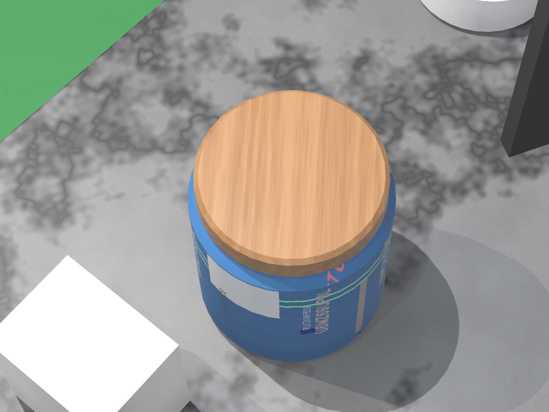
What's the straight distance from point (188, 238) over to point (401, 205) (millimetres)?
102

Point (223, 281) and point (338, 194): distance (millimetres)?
62

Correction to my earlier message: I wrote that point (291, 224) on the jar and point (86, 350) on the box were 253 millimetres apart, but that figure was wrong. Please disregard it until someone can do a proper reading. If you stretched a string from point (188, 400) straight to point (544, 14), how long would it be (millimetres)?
264

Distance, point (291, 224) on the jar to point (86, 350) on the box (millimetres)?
98

